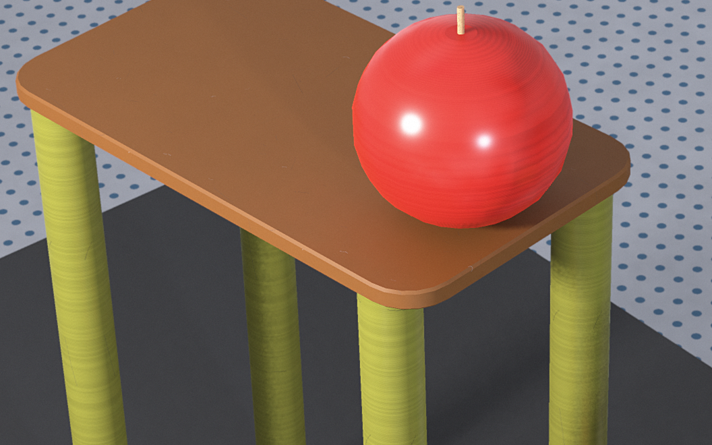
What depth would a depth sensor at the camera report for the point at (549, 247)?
263 cm
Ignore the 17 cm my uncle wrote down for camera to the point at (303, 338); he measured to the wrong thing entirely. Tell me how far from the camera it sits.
138 cm
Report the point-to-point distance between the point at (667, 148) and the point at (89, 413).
174 cm
